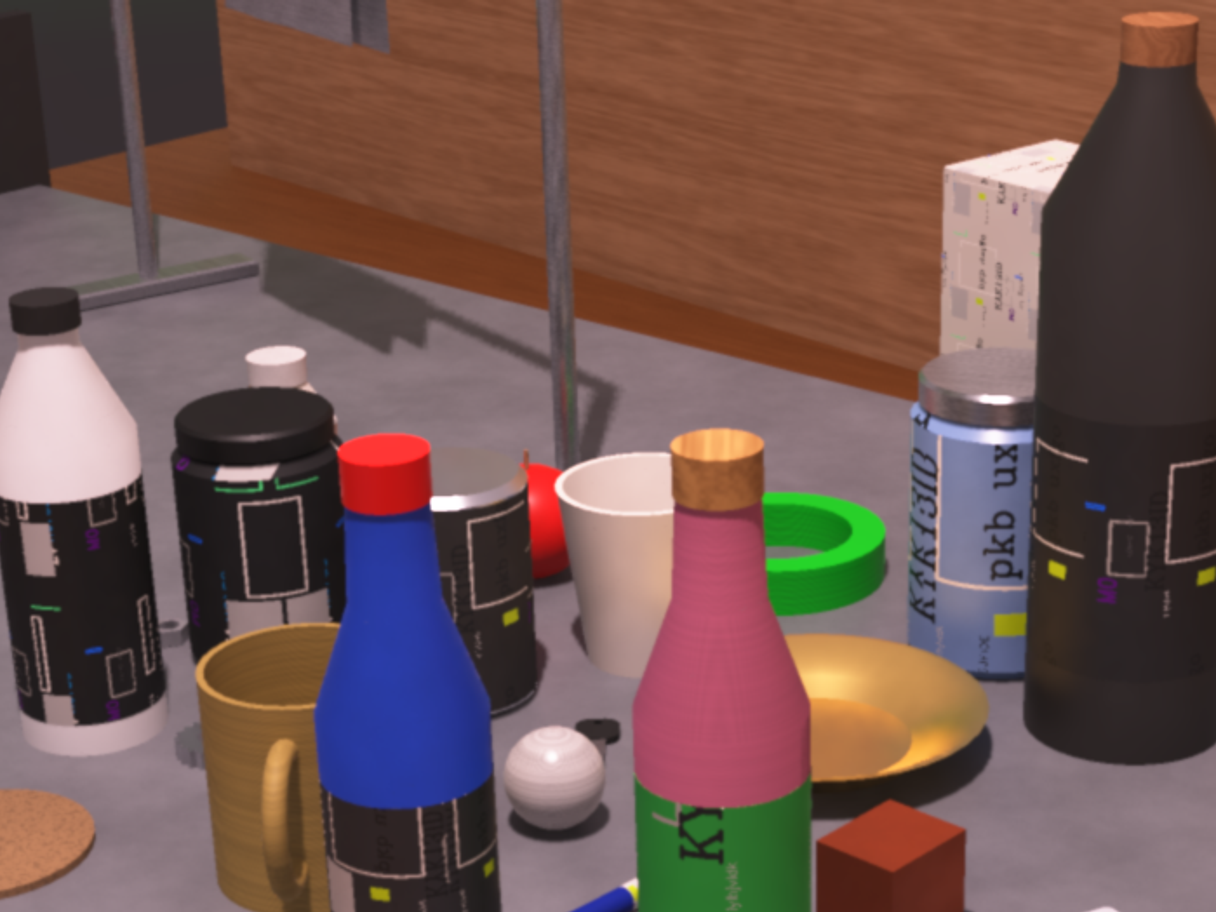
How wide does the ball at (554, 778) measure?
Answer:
1.6 inches
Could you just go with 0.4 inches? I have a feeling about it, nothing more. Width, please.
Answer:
1.6 inches
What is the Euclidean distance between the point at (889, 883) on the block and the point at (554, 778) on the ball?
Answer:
6.5 inches
